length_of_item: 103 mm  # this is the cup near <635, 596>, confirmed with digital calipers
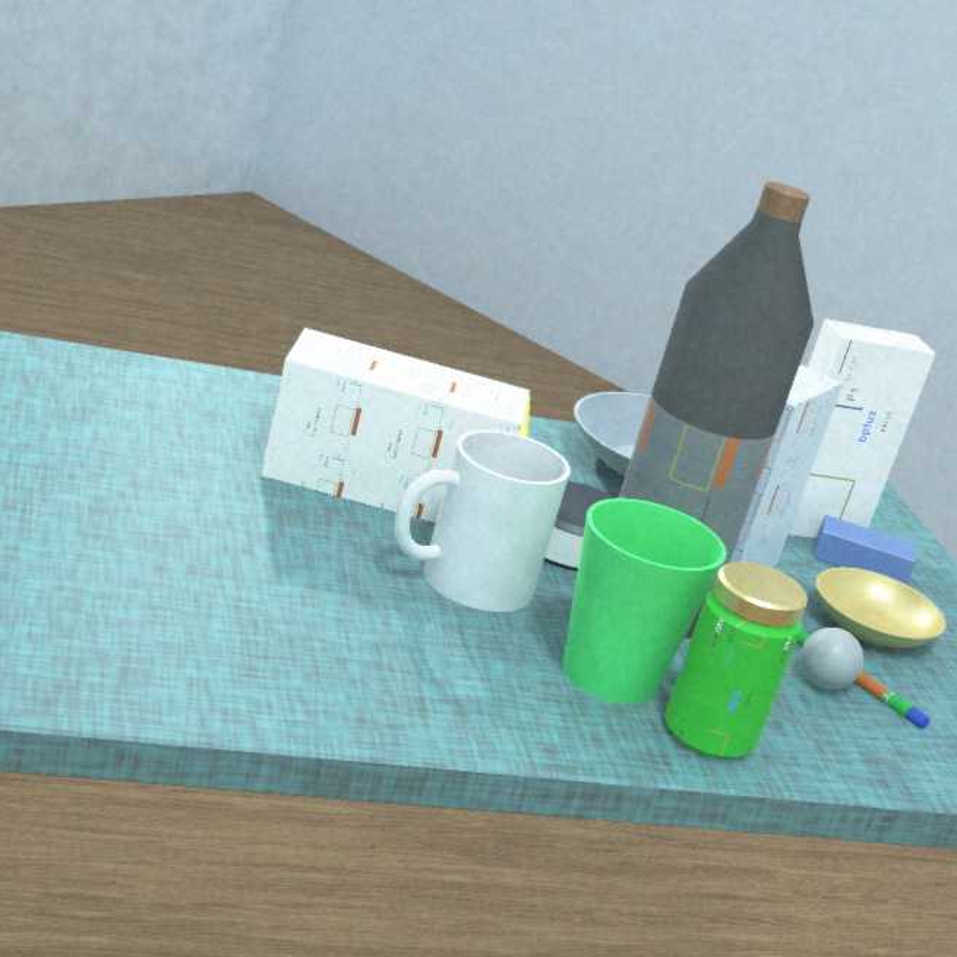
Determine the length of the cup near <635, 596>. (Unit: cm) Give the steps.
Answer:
True size ≈ 10.3 cm (from the question)
Answer: 10.3 cm
